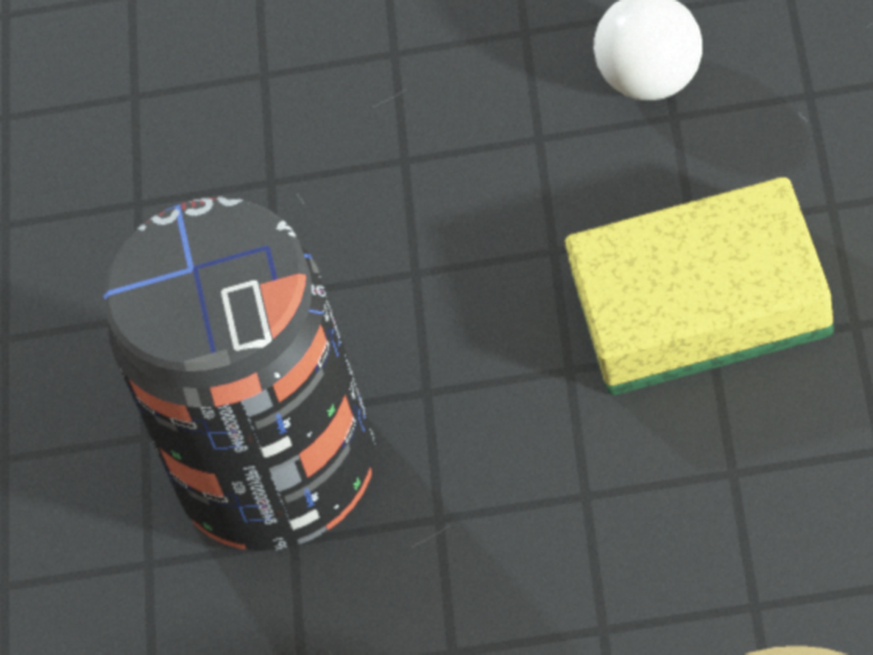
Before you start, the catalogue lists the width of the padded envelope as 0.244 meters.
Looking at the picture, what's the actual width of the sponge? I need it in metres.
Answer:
~0.061 meters
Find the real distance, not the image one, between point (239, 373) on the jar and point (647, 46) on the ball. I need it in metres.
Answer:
~0.24 meters
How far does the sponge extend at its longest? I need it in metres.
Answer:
~0.086 meters
